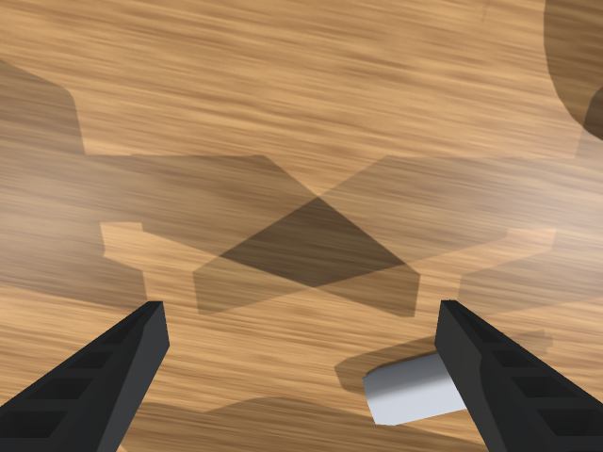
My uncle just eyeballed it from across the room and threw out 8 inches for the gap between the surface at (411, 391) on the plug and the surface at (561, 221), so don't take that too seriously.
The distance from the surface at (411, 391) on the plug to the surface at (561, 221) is 3 inches.
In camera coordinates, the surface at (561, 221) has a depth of 4 inches.
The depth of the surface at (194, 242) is 5 inches.
